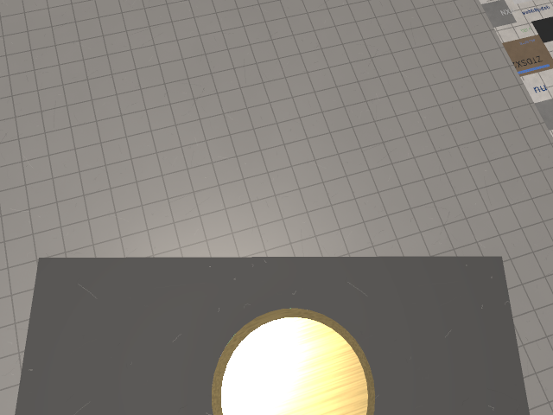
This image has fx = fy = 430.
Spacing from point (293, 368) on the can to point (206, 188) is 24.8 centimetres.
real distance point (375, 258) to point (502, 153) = 19.4 centimetres.
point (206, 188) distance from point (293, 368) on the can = 24.8 centimetres.
